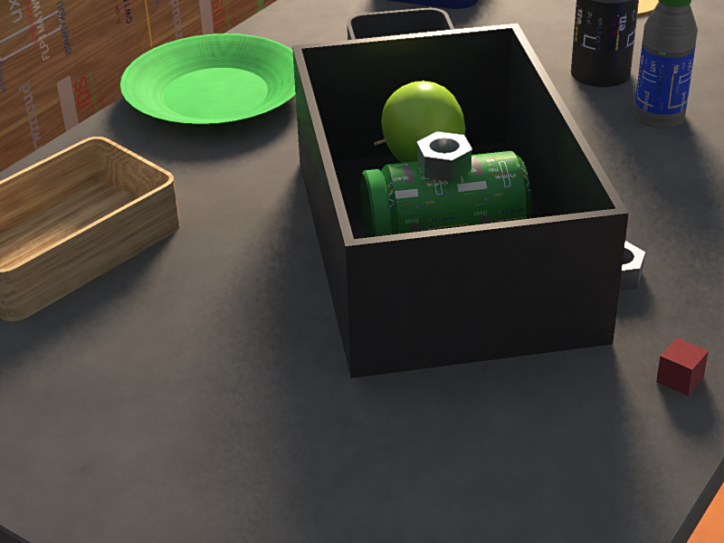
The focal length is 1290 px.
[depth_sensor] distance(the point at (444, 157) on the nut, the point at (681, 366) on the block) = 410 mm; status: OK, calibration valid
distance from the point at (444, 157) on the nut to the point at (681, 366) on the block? 410 mm
